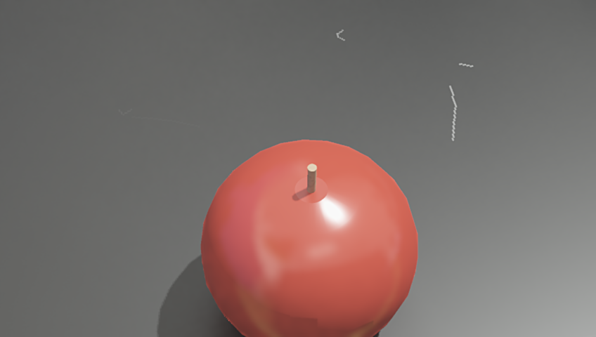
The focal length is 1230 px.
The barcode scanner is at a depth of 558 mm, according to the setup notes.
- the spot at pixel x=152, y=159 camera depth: 420 mm
